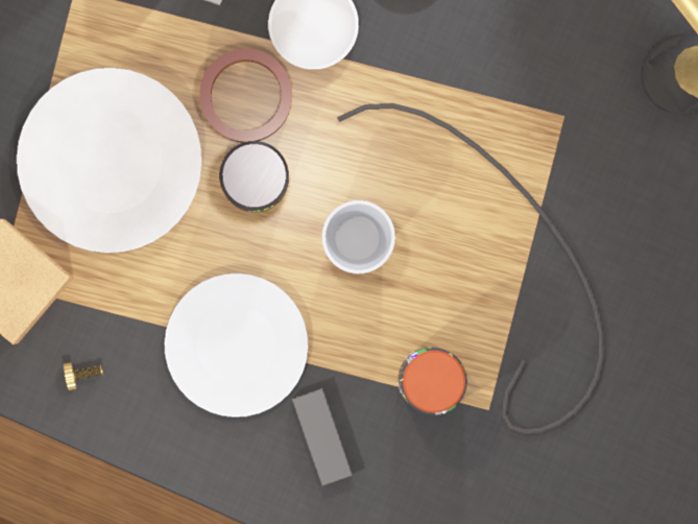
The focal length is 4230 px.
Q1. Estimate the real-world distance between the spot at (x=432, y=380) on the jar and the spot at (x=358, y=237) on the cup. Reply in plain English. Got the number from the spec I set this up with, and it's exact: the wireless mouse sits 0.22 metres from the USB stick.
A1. Around 0.21 metres, point to point.

